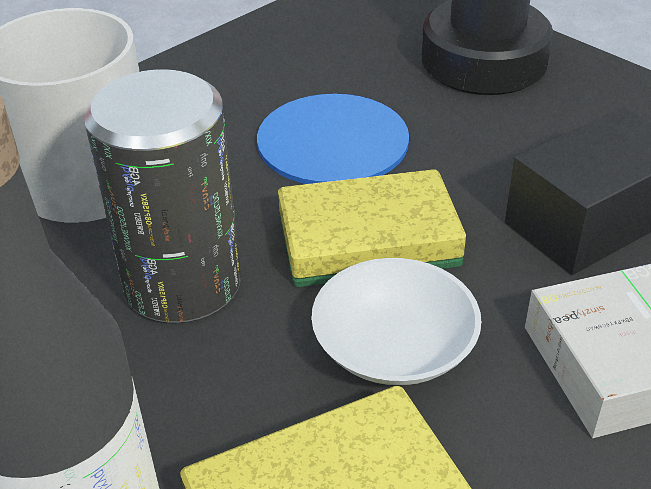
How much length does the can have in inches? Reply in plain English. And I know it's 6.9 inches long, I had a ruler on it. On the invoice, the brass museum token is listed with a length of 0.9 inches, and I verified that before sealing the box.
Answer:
The stated value is 6.9 inches.
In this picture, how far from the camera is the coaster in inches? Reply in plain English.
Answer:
Depth: 32 inches.
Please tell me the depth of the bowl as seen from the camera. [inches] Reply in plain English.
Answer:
25.4 inches from the camera.
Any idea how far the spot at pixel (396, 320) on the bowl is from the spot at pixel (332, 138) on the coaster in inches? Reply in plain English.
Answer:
It comes to 8.9 inches.
